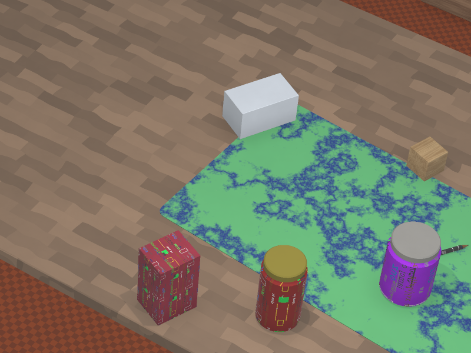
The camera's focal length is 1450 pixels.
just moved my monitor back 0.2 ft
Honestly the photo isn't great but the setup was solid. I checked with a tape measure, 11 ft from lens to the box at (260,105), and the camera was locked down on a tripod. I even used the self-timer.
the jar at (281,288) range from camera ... 9.5 ft
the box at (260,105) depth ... 11 ft
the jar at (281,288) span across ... 0.3 ft
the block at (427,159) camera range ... 10.8 ft
